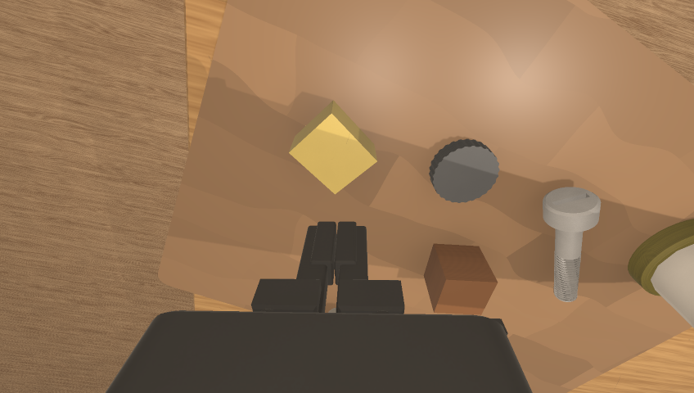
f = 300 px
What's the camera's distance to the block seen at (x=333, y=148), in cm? 21 cm
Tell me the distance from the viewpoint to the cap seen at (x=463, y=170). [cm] 23.8 cm
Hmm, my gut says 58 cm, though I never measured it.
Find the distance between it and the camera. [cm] 23.8 cm
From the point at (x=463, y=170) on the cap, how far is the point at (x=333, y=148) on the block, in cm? 10.5 cm
